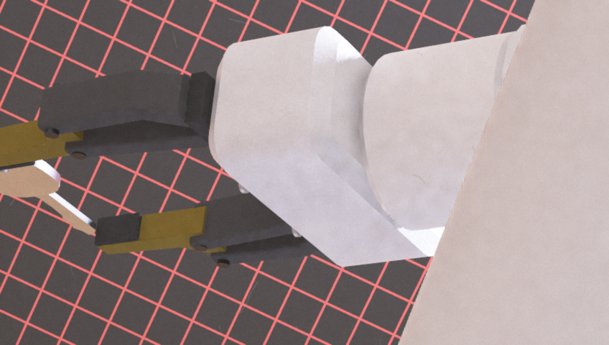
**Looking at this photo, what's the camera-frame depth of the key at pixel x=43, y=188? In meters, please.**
0.668 m

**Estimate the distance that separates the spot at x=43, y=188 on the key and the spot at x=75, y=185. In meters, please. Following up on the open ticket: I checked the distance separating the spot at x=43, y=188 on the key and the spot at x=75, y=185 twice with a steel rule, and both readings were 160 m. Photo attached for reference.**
Roughly 2.302 m. The 160 m figure must have the wrong number or unit.

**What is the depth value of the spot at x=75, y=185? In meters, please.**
2.956 m

